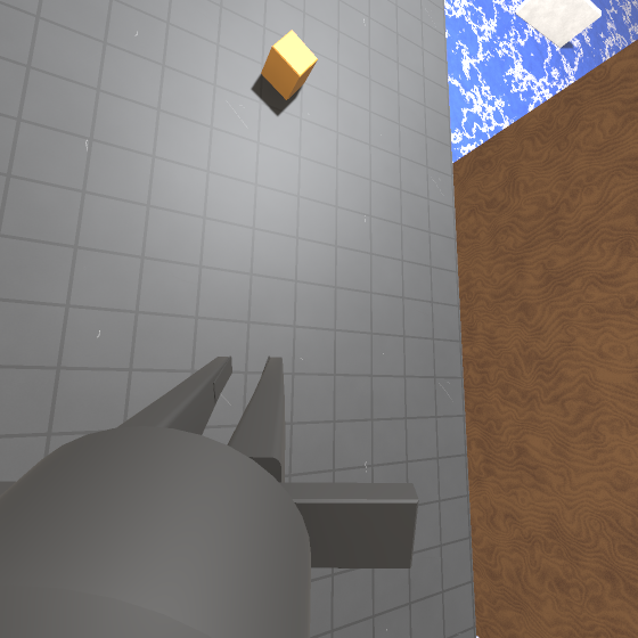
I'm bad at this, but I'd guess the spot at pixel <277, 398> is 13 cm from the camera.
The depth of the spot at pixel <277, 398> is 12 cm.
